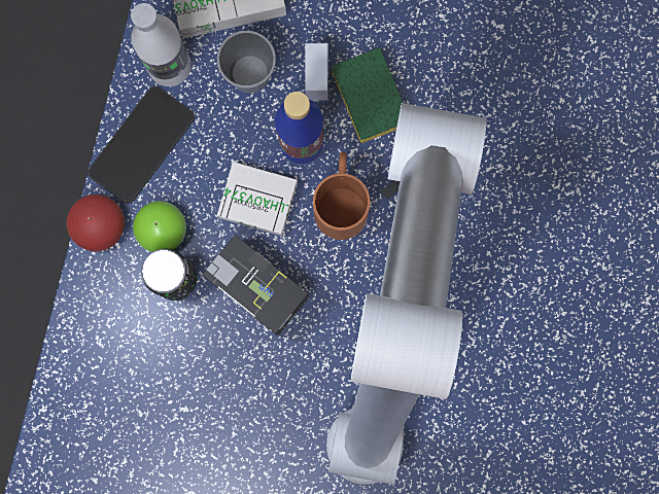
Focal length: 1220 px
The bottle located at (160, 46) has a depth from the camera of 1.52 m.
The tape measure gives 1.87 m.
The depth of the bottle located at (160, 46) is 1.87 m.
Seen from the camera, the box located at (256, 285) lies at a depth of 1.93 m.
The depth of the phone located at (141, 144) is 2.05 m.
